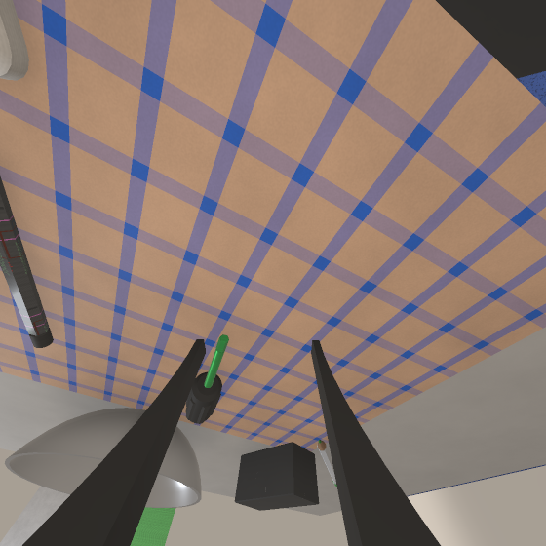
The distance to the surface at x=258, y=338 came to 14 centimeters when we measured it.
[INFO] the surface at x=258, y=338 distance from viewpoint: 14 centimeters.
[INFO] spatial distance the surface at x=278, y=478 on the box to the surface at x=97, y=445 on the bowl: 17 centimeters.
